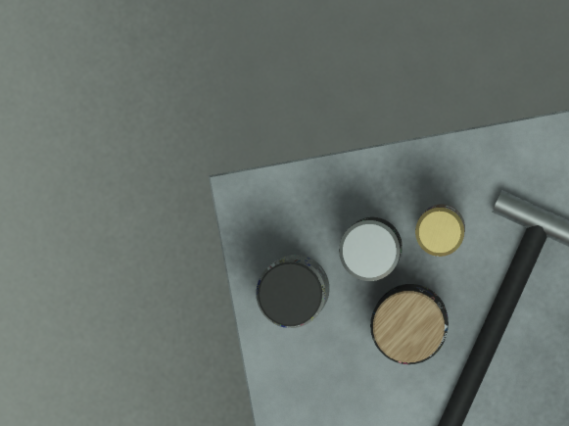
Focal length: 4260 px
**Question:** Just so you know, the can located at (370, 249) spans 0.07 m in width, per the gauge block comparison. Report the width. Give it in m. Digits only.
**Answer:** 0.07

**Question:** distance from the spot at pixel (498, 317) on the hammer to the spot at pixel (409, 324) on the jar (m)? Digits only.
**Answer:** 0.13

